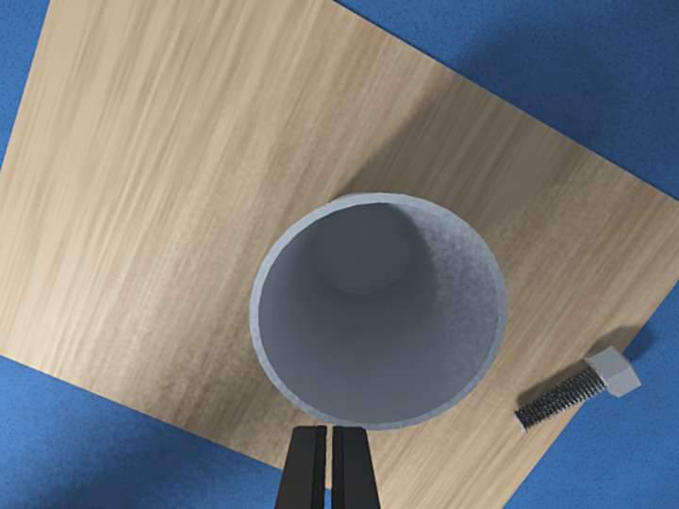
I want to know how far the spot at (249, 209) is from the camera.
23.4cm
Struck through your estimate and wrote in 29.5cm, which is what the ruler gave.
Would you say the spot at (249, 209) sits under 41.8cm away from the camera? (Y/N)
Y
